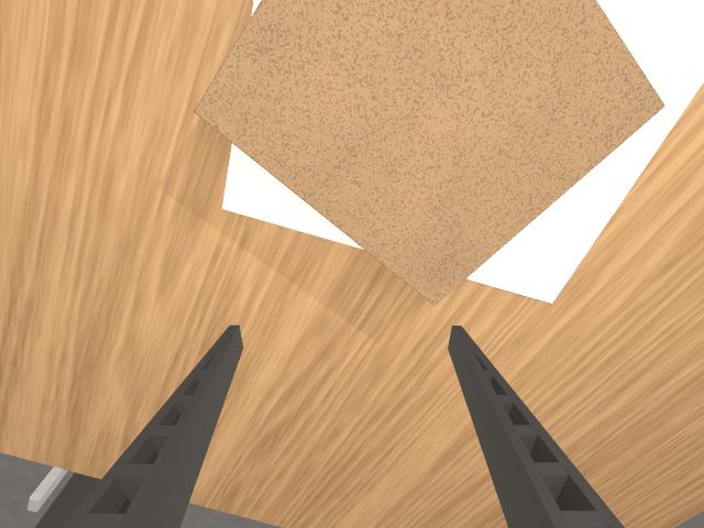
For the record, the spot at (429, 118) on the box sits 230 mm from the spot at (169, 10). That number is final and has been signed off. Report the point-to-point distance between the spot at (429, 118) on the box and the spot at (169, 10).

230 mm

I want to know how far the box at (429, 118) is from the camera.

~276 mm

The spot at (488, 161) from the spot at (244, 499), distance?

~646 mm

